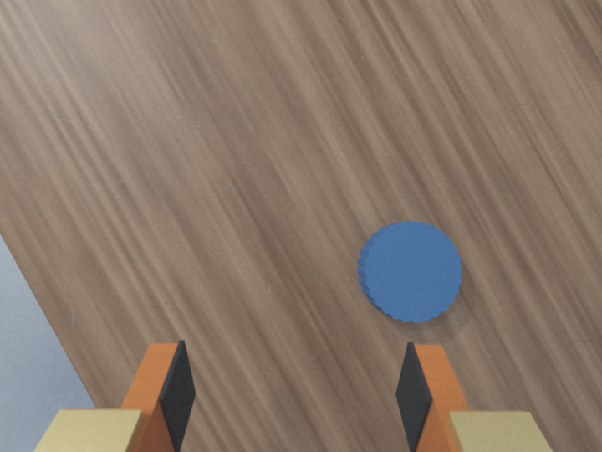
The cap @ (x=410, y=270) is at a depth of 0.162 m.
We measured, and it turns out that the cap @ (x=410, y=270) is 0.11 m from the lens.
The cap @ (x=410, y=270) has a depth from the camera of 0.11 m.
